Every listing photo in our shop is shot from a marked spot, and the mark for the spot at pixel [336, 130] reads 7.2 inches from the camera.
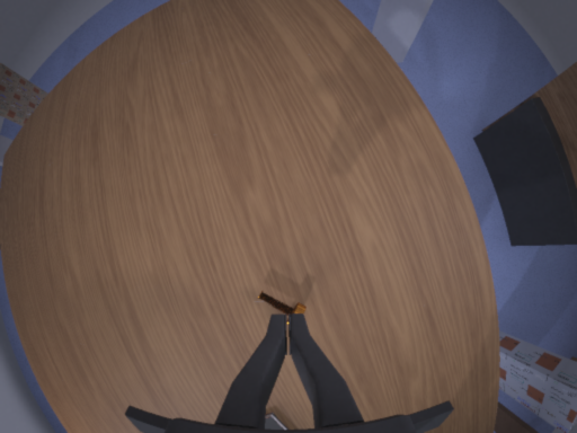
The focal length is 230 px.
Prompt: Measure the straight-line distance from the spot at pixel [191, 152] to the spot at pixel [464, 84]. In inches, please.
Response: The distance from the spot at pixel [191, 152] to the spot at pixel [464, 84] is 58.6 inches.

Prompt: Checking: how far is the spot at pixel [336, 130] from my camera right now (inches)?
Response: Seen from the camera, the spot at pixel [336, 130] lies at a depth of 7.2 inches.

